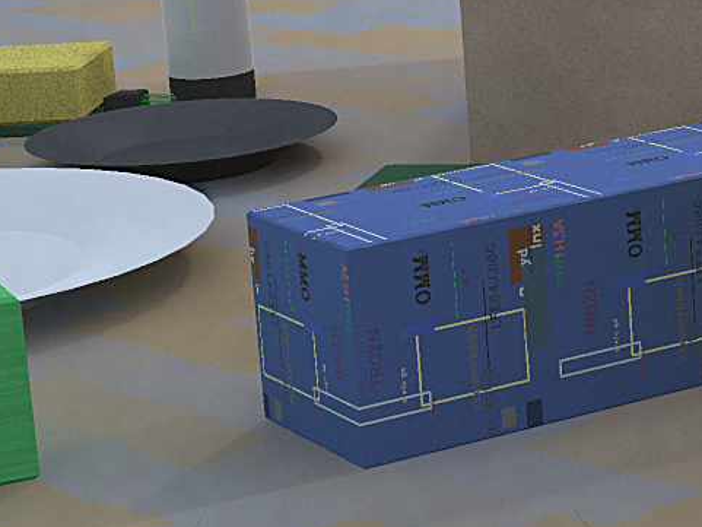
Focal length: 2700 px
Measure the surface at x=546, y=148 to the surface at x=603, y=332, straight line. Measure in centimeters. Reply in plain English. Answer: As the crow flies, the surface at x=546, y=148 to the surface at x=603, y=332 is 24 cm.
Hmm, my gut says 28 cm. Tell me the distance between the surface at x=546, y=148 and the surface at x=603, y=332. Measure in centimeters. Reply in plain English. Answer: Straight-line distance, the surface at x=546, y=148 to the surface at x=603, y=332: 24 cm.
